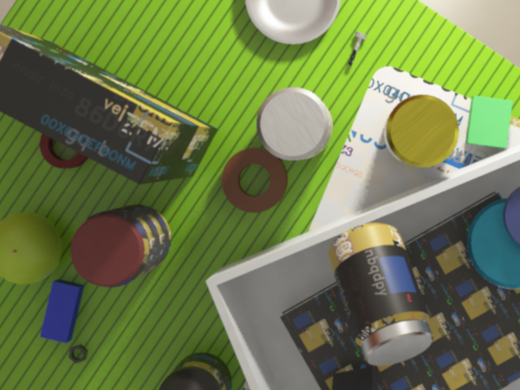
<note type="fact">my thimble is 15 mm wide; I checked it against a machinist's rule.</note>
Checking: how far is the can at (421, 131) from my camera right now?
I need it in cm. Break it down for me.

Physical span ≈ 6.7 cm
Endpoints: (384, 130), (458, 130)
Span in the image = 458 − 384 = 74 px
Focal length ≈ 1190 px
Depth = focal length × physical span / span in the image = 1190 × 6.7 / 74 = 107.7 cm
